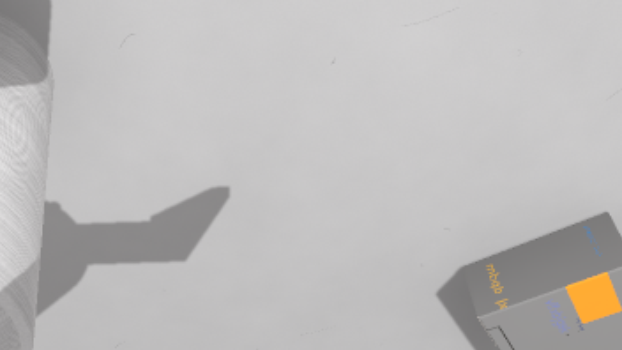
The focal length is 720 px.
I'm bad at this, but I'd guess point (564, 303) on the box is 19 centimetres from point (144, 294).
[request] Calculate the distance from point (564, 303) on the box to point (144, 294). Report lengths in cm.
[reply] Estimated: 19.8 centimetres.
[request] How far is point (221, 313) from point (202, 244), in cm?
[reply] That's roughly 5.4 centimetres.
